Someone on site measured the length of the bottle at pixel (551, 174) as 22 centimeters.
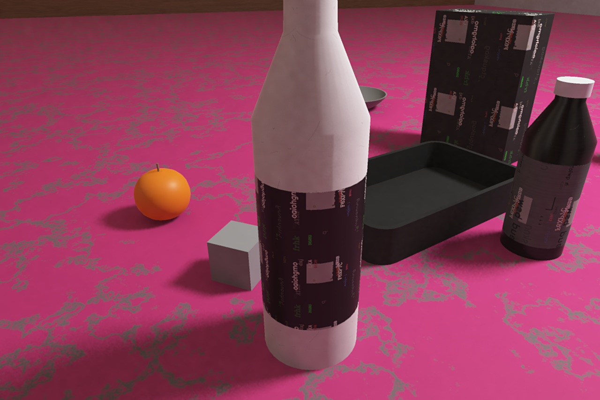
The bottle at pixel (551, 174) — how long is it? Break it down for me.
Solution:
True size ~ 22.0 cm (given)
No estimate is needed, so the answer is 22.0 cm.
